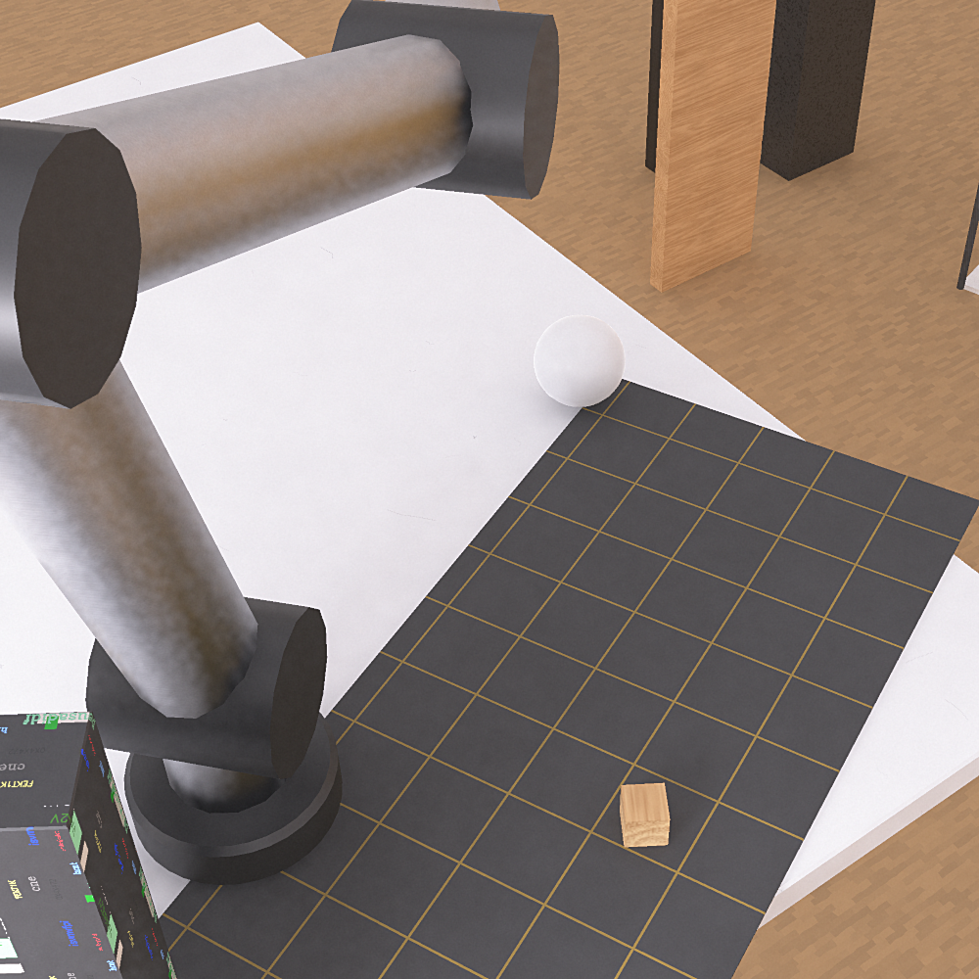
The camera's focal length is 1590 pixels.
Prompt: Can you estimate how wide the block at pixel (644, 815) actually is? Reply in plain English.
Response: The span of the block at pixel (644, 815) from edge to edge is 26 millimetres.

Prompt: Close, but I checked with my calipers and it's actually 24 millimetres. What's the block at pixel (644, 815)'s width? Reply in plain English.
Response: Width-wise, the block at pixel (644, 815) comes in at 24 millimetres.

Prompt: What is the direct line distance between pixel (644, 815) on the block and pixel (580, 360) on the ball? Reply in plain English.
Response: Between pixel (644, 815) on the block and pixel (580, 360) on the ball, the distance is 331 millimetres.

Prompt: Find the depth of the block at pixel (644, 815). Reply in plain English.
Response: The camera is separated from the block at pixel (644, 815) by 793 millimetres.

